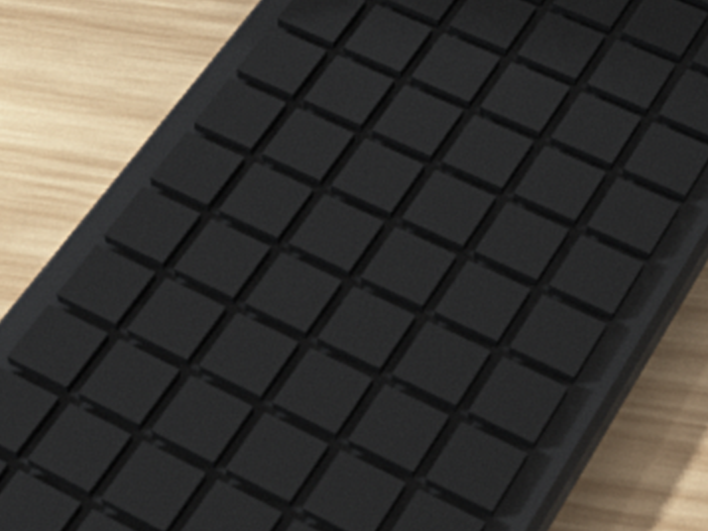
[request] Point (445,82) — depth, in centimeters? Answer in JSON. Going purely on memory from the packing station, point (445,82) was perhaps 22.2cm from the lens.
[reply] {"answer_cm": 48.6}
